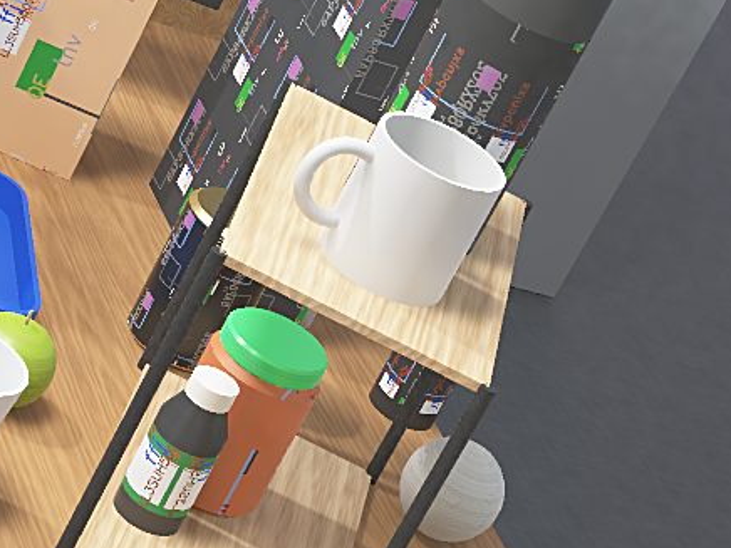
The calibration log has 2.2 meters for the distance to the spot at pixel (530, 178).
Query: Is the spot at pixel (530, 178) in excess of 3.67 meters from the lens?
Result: no
